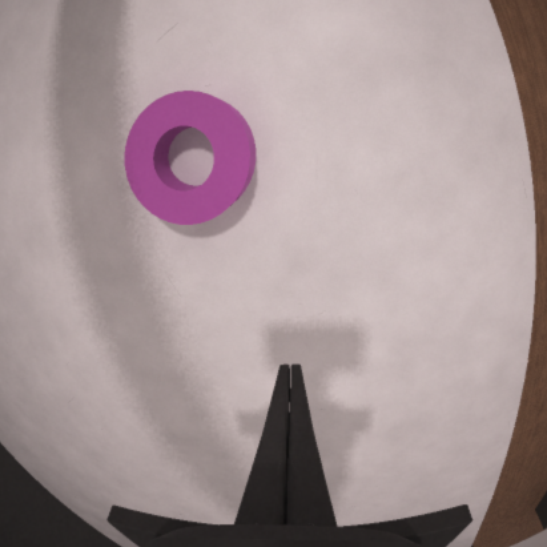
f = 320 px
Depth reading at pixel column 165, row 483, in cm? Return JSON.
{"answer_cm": 30.1}
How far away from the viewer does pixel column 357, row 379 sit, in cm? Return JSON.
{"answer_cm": 21}
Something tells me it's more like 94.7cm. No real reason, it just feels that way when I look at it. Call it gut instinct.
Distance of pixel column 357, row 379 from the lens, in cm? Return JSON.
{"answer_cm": 21}
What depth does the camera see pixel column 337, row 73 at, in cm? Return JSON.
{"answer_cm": 13.7}
